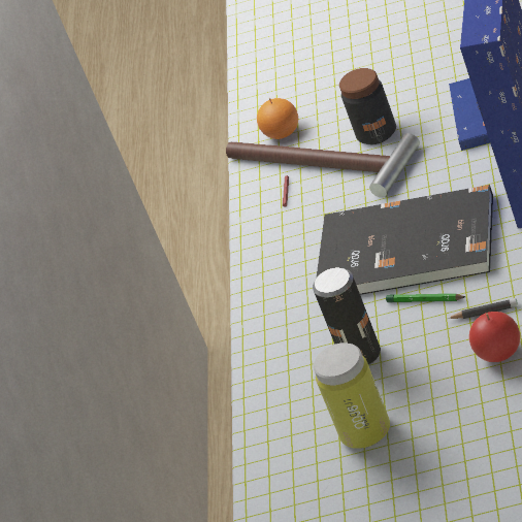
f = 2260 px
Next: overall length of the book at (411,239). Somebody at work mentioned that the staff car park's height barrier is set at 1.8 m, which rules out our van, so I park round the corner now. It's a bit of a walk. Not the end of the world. 0.24 m
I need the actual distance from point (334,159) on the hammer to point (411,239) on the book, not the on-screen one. 0.24 m
